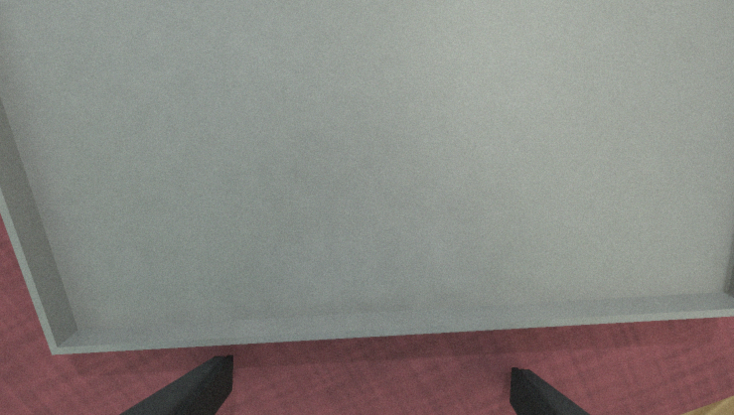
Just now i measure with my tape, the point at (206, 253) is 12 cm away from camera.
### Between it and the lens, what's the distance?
12 cm.

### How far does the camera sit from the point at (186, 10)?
10 cm.

